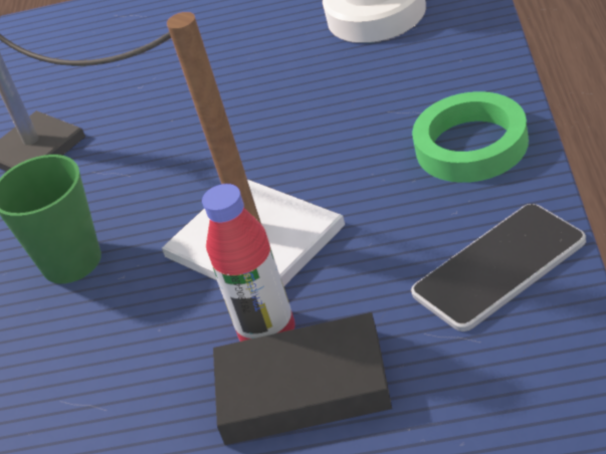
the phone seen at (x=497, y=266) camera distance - 101.2 centimetres
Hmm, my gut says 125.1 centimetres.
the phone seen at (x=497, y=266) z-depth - 101.2 centimetres
